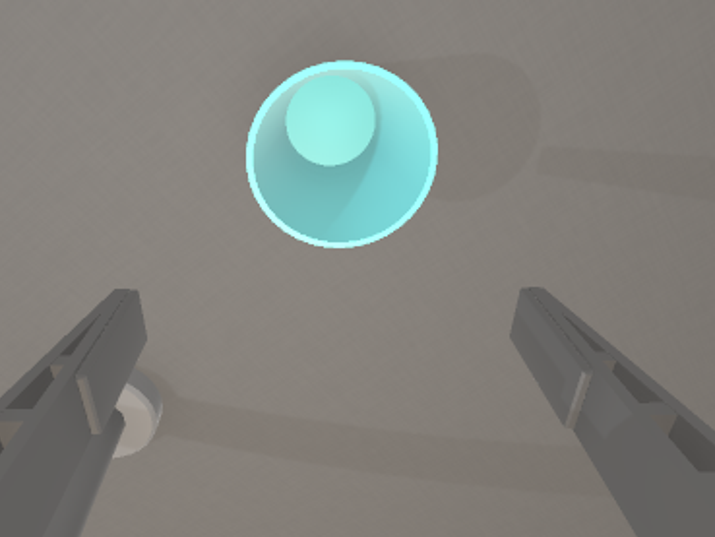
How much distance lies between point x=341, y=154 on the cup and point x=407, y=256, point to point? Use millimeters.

Approximately 92 mm

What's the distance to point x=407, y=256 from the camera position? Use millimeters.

Approximately 342 mm

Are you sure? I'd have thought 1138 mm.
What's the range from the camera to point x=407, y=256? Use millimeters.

Approximately 342 mm

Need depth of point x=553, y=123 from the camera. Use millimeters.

Approximately 306 mm

